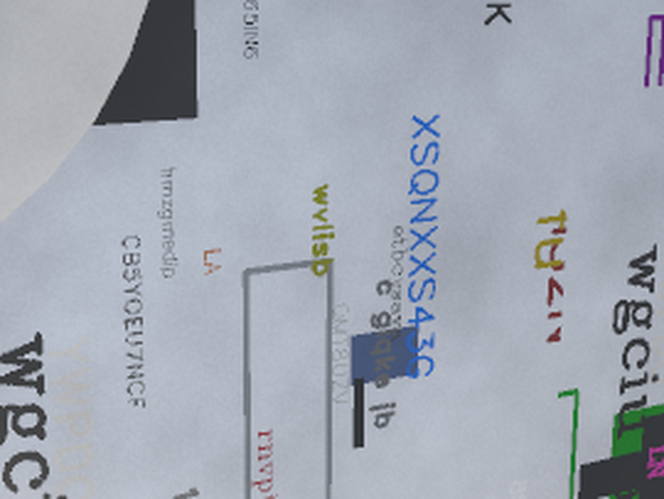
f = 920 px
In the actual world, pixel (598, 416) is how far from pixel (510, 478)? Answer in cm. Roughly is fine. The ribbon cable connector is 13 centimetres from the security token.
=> approximately 3 centimetres
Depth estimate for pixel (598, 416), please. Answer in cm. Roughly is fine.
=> approximately 29 centimetres
